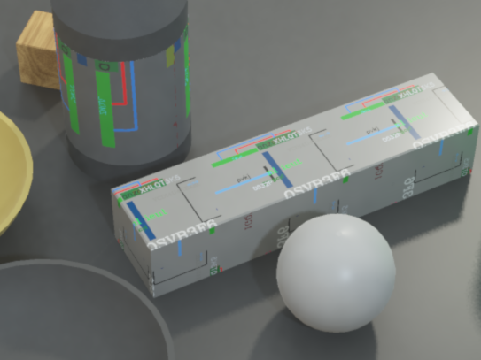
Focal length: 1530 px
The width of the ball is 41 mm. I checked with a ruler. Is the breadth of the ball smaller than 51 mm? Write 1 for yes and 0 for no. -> 1
